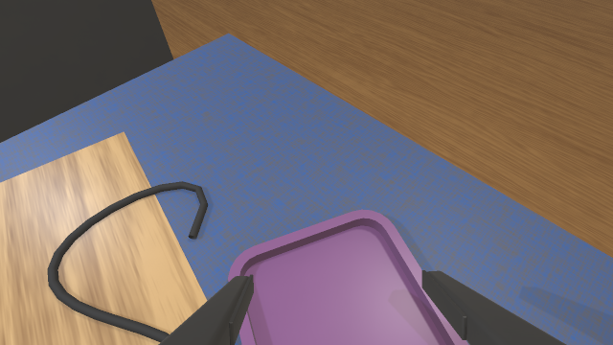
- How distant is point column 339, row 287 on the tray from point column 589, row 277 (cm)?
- 17.5 cm.
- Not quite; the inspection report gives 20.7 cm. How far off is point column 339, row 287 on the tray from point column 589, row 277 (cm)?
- 20.7 cm.
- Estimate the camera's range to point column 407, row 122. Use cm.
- 184.1 cm.
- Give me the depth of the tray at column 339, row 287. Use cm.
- 26.9 cm.
